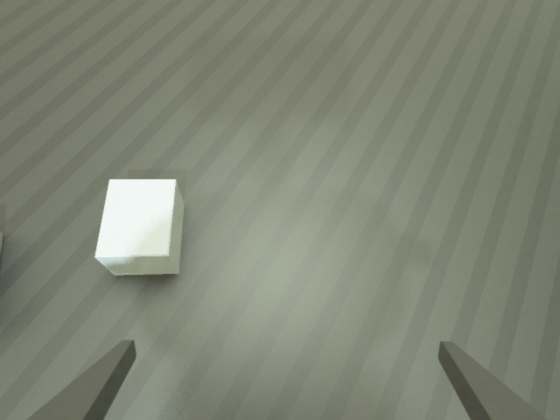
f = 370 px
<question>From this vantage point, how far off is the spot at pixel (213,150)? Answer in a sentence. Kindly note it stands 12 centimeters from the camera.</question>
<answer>The camera is 12 centimeters from the spot at pixel (213,150).</answer>
